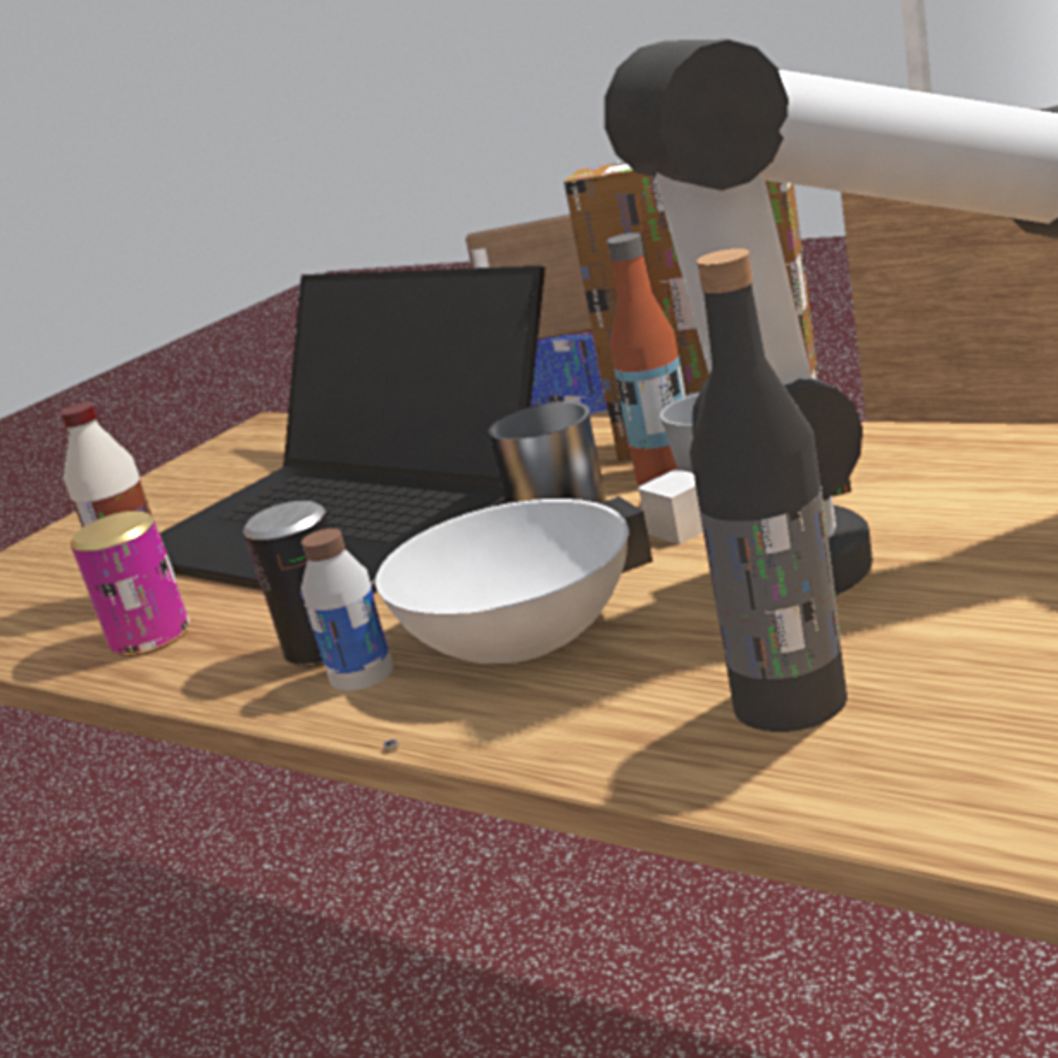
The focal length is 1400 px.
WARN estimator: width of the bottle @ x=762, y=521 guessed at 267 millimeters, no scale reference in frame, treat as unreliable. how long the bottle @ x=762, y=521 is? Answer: 304 millimeters
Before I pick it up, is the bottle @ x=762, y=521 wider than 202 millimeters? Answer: No
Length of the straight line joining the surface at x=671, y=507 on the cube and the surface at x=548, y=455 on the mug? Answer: 114 millimeters
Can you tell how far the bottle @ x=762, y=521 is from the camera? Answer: 837 millimeters
